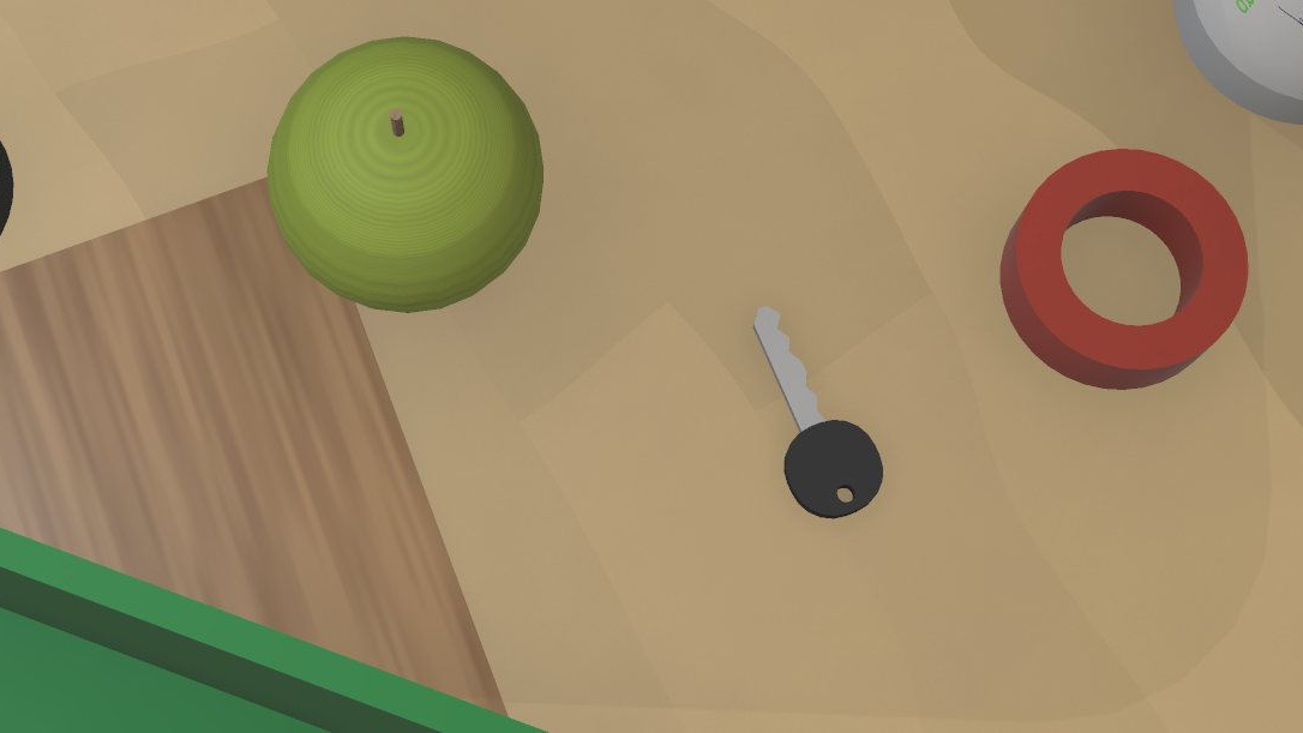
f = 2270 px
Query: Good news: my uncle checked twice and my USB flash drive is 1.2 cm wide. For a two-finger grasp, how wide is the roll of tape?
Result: 5.6 cm
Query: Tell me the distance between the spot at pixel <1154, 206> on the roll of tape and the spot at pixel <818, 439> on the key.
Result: 9.5 cm
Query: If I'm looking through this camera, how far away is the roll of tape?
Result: 52.3 cm
